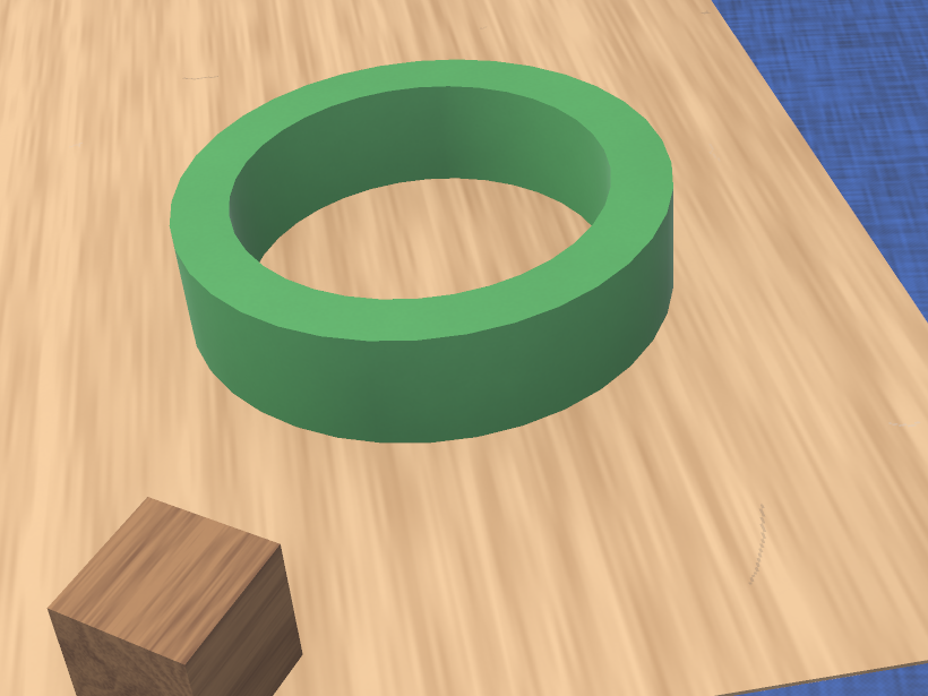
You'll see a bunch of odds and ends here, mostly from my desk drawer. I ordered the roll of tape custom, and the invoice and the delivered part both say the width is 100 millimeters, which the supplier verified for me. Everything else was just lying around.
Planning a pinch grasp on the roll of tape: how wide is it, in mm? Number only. 100
